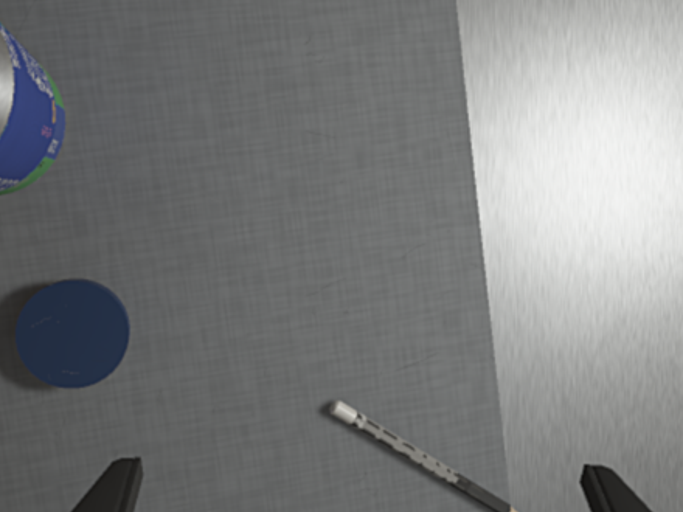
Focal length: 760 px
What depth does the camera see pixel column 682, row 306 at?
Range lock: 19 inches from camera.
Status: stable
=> 19 inches
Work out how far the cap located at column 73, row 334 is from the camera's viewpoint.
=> 15.3 inches
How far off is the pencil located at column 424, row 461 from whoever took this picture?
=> 17.4 inches
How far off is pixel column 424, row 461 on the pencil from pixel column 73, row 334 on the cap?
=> 8.2 inches
